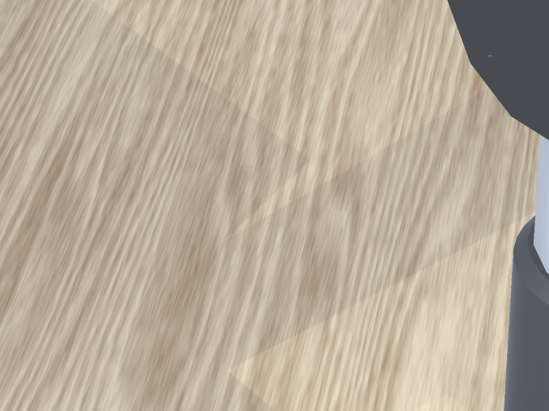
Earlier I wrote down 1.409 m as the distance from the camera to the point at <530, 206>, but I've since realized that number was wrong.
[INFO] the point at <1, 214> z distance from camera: 1.2 m.
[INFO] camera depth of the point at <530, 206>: 1.244 m.
